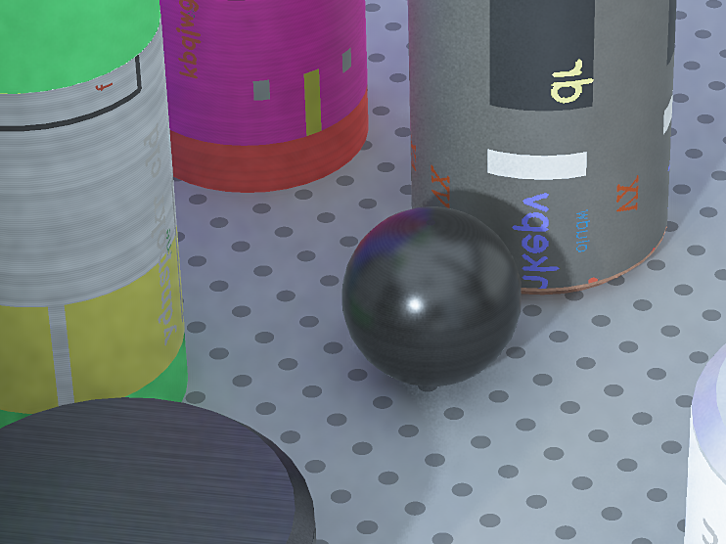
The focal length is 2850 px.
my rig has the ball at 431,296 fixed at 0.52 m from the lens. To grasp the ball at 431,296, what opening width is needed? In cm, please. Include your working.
Depth = 52.0 cm (from the question)
Edge pixels: (341, 296), (521, 296)
Apparent size = 521 − 341 = 180 px
Physical size = depth × apparent size / focal length = 52.0 × 180 / 2850 = 3.3 cm
